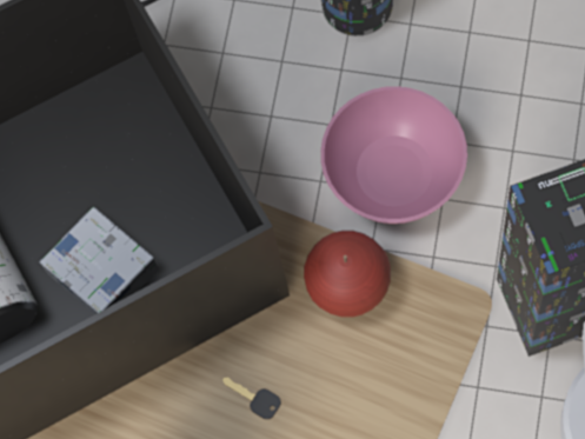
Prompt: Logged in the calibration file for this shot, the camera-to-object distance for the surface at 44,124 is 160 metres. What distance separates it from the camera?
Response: It looks closer to 1.42 metres, so I'd double-check that 160 metres.

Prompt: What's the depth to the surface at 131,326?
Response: approx. 1.23 metres

